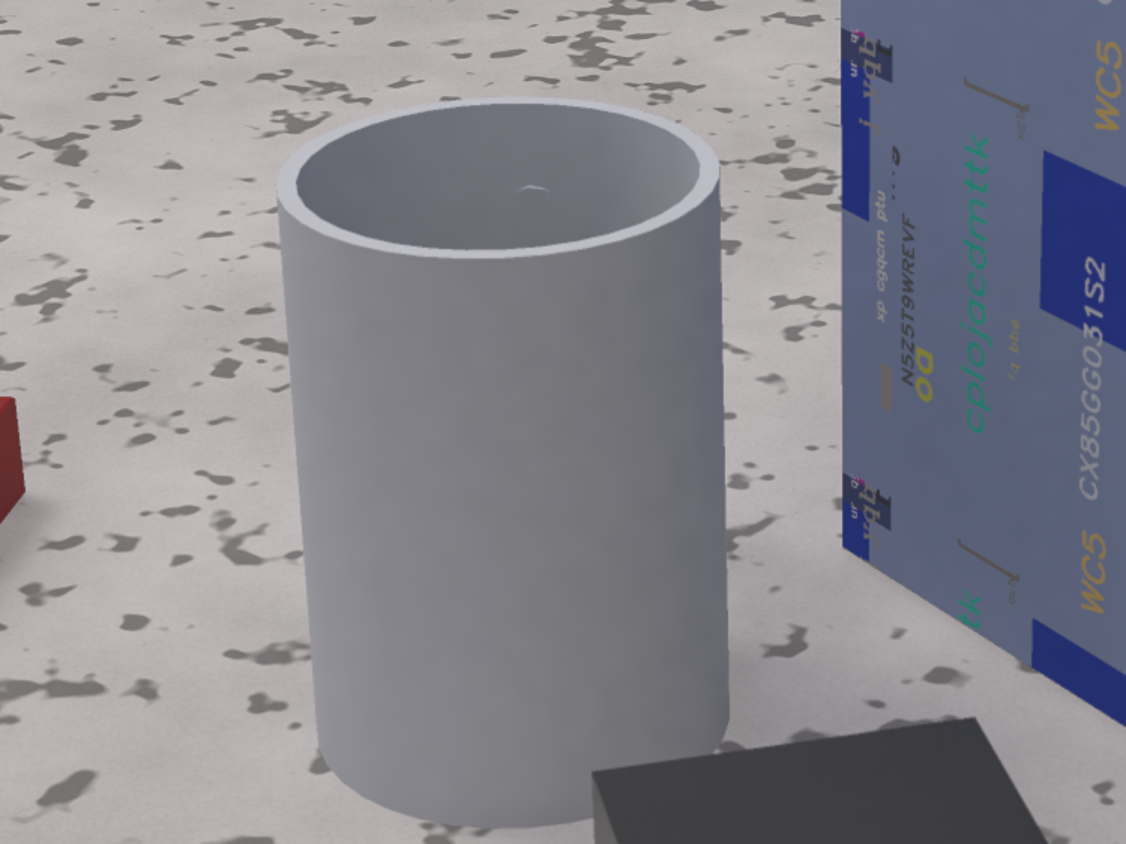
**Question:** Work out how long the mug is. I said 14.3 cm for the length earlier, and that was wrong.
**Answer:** ~11.6 cm.

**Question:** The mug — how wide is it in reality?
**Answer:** ~6.5 cm.

